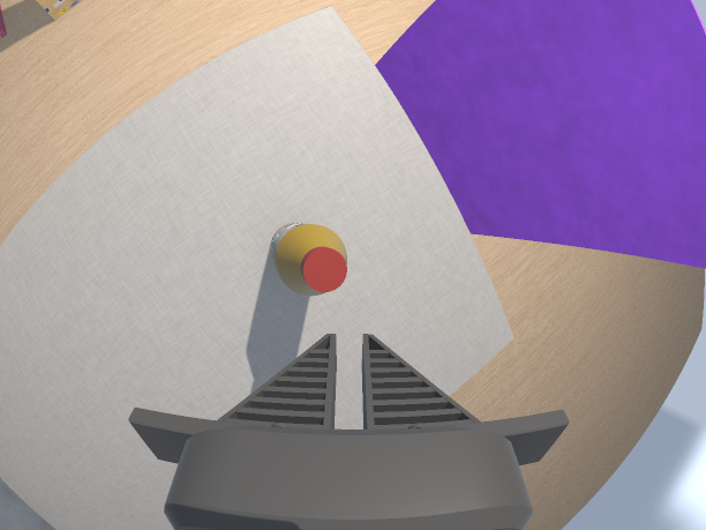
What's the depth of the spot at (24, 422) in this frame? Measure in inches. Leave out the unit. 11.3
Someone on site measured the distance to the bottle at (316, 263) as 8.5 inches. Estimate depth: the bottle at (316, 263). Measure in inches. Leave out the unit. 8.5
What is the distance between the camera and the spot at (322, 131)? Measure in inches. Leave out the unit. 14.6
